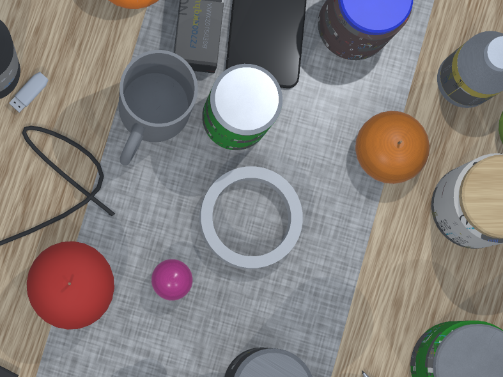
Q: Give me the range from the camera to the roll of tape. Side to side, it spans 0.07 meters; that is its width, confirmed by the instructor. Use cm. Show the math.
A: Physical size ≈ 7.0 cm, as given
Opposite edges: (199, 217), (302, 217)
Apparent size = 302 − 199 = 103 px
Focal length ≈ 1510 px
Depth = focal length × physical size ÷ apparent size = 1510 × 7.0 ÷ 103 = 102.6 cm
